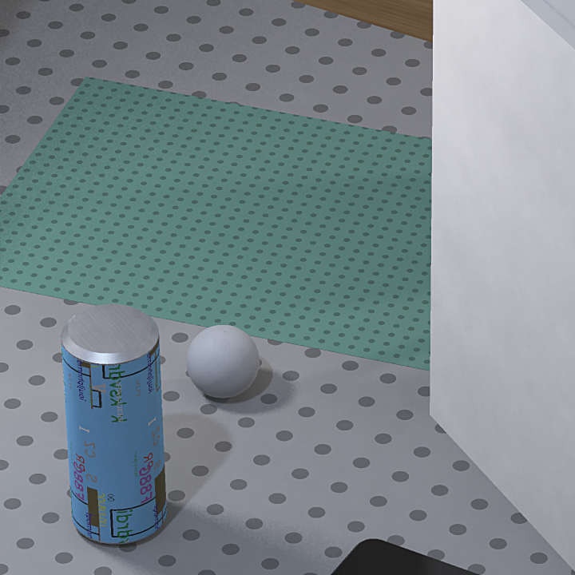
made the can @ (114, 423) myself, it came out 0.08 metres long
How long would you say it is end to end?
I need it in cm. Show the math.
Physical size = 8.0 cm (as stated)
So the length is 8.0 cm.
